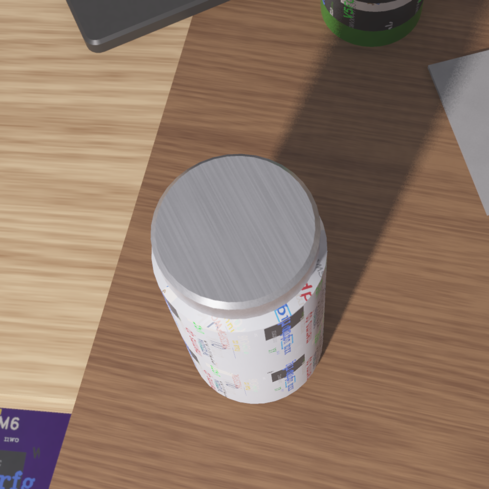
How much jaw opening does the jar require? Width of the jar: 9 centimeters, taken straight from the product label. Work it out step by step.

Actual size = 9.0 cm, as given
There's nothing to calculate: the width is 9.0 cm.
